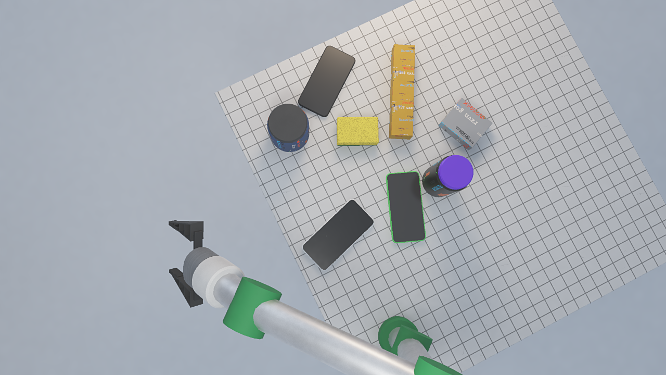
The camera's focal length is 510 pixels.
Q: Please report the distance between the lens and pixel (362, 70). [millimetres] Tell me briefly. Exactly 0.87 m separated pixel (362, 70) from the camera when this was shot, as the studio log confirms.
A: 870 millimetres, going by the figure you gave.
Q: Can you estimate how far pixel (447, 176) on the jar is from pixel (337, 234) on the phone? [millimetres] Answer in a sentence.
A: It comes to 207 millimetres.
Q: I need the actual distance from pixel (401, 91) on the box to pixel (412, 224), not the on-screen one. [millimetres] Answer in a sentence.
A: It comes to 220 millimetres.
